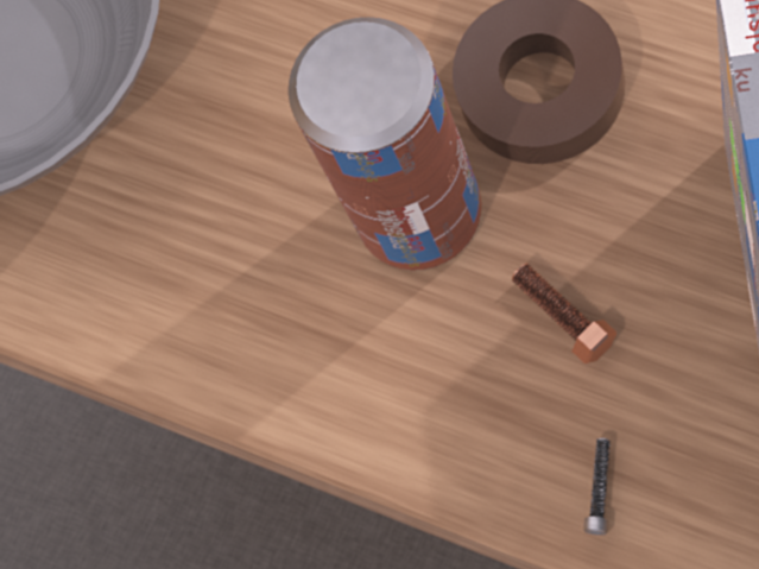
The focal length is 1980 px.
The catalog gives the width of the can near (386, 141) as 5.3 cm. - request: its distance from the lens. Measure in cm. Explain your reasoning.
Real size ~ 5.3 cm (your figure)
Edges: (322, 169), (453, 119)
Apparent size = sqrt((453 - 322)**2 + (169 - 119)**2) = 140 px
Depth = focal length * real size / apparent size = 1980 * 5.3 / 140 = 75.0 cm
